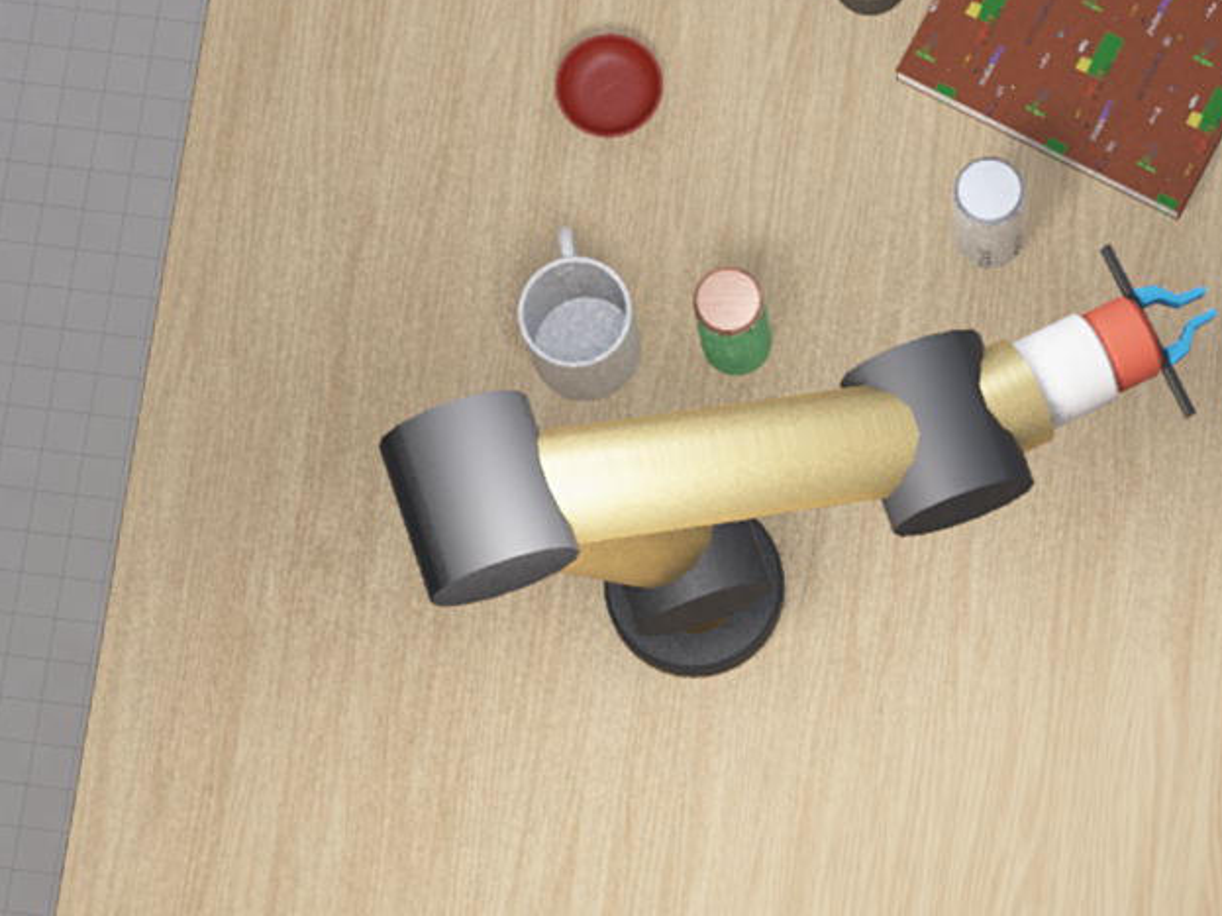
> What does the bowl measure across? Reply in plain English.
For the bowl, the width is 0.08 m.
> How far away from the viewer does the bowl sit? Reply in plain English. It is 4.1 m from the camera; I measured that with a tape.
In camera coordinates, the bowl has a depth of 4.1 m.
